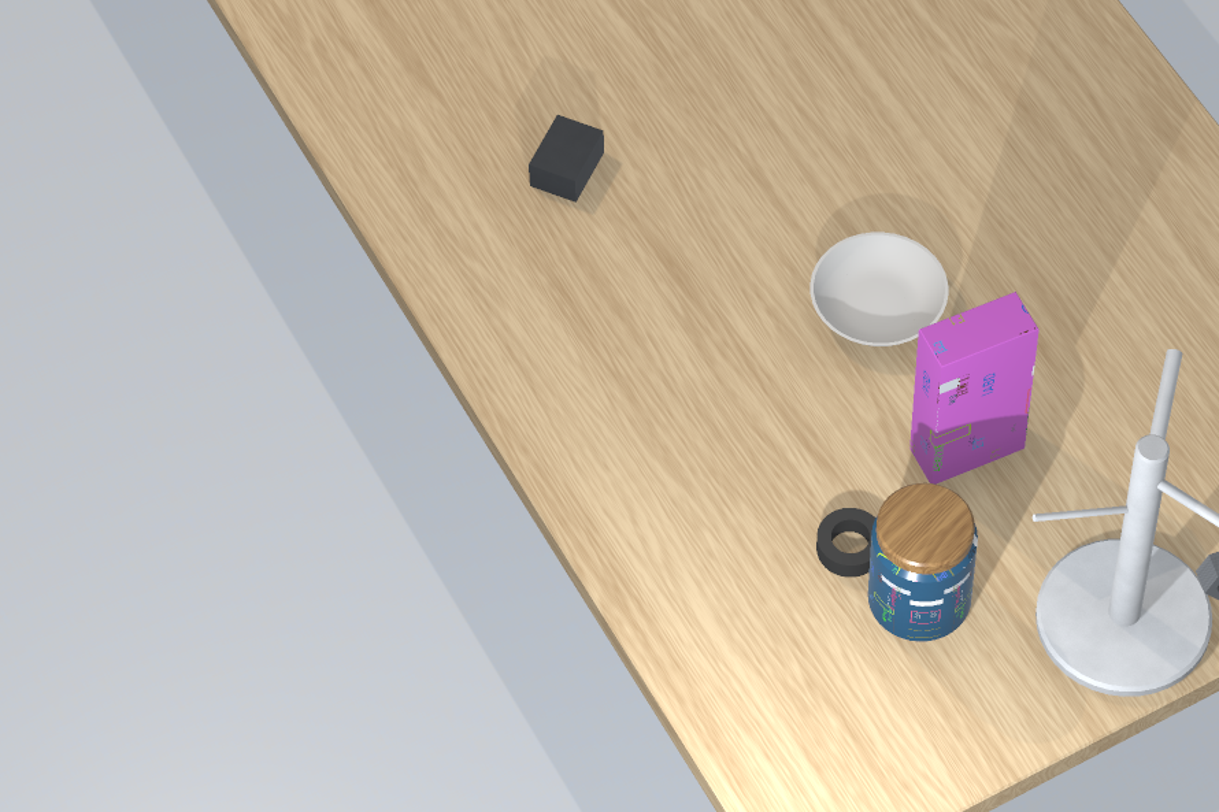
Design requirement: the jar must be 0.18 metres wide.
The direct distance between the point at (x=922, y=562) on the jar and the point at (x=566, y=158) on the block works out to 0.55 metres.
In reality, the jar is 0.08 metres wide.
